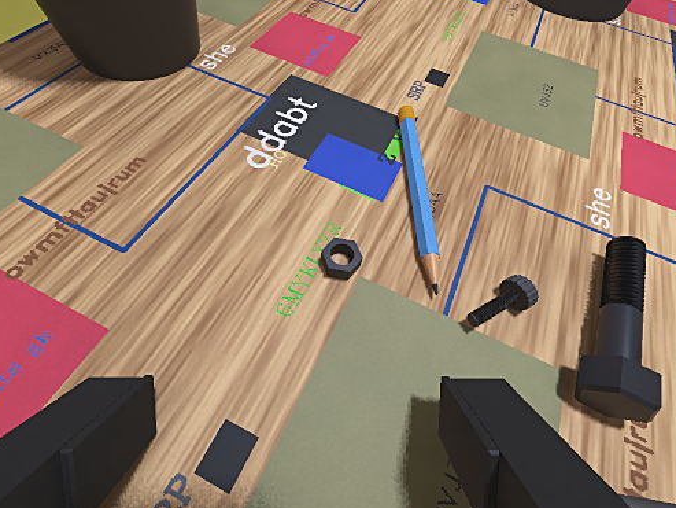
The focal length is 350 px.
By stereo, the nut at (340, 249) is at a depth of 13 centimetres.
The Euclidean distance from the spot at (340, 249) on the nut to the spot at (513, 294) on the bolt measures 6.2 centimetres.
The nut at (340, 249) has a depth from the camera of 13 centimetres.
